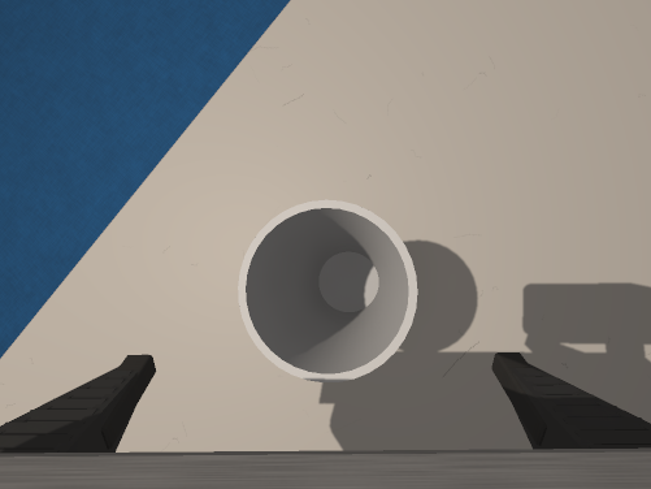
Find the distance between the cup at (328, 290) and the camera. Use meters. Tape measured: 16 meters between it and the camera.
It looks closer to 0.238 meters, so I'd double-check that 16 meters.
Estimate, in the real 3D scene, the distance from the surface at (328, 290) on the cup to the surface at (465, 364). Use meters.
That's roughly 0.098 meters.
